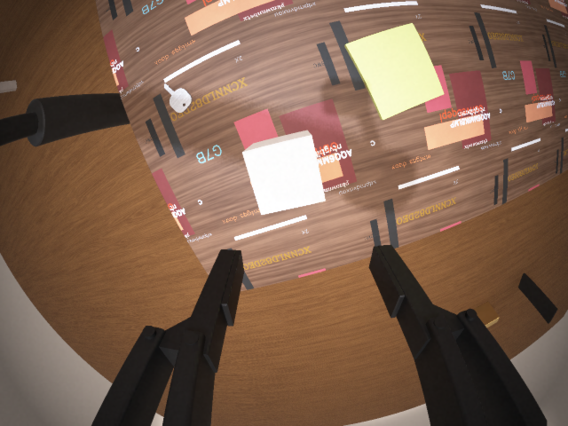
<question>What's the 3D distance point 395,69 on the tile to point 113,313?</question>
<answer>About 243.2cm</answer>
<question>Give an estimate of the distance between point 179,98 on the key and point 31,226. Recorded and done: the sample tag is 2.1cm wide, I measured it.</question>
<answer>About 249.2cm</answer>
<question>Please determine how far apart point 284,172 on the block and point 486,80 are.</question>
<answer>About 32.2cm</answer>
